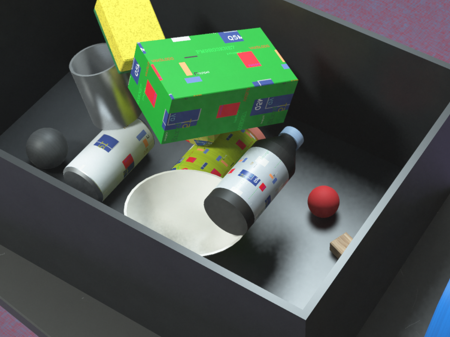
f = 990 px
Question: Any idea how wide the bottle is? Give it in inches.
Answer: 2.4 inches

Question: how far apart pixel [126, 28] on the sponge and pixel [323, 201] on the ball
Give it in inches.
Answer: 13.3 inches

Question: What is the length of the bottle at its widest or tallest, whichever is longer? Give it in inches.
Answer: 6.3 inches

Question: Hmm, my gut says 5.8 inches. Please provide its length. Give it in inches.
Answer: 6.3 inches

